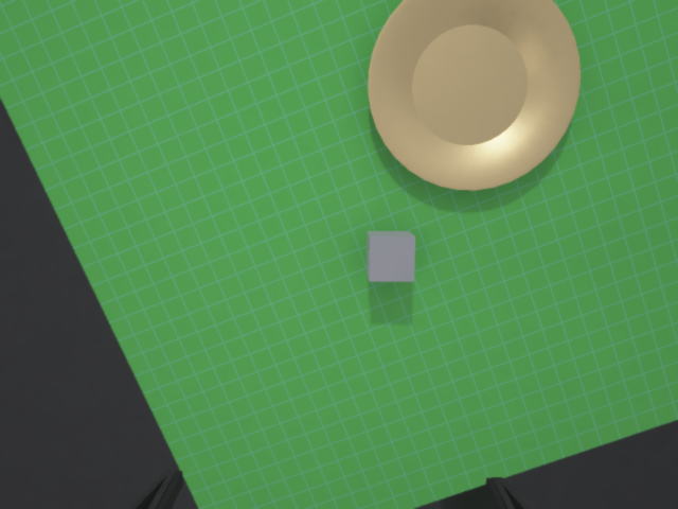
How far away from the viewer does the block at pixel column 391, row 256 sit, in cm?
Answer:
~35.9 cm
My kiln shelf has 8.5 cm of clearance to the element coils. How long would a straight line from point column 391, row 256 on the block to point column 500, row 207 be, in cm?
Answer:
~10.4 cm
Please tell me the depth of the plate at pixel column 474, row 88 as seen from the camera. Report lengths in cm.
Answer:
~36.7 cm
